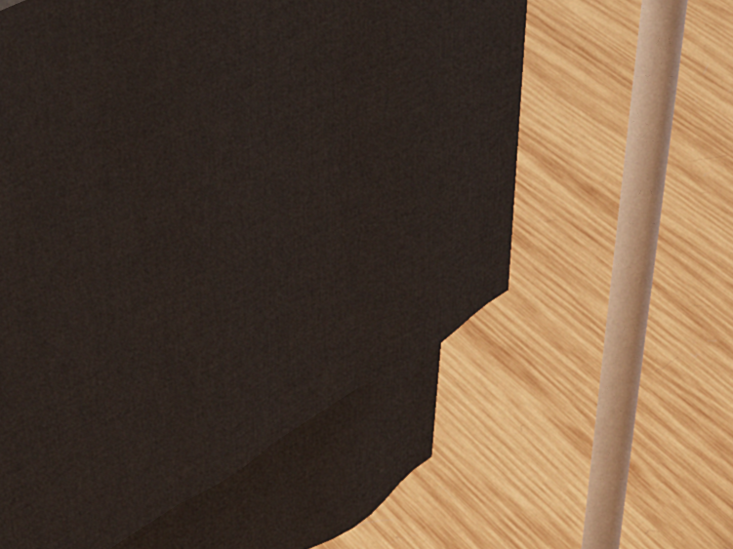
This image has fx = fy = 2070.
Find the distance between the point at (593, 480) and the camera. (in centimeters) 72
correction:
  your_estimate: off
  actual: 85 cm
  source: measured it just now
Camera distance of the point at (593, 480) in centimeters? 85
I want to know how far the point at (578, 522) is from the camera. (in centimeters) 102.6
